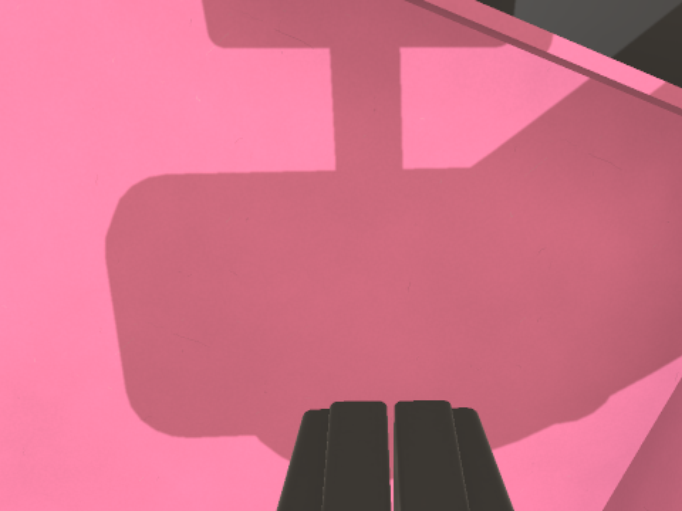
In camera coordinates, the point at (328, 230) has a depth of 18.1cm.
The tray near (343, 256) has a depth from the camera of 18.4cm.
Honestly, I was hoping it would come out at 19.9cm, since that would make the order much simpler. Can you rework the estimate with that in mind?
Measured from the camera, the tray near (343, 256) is 18.4cm away.
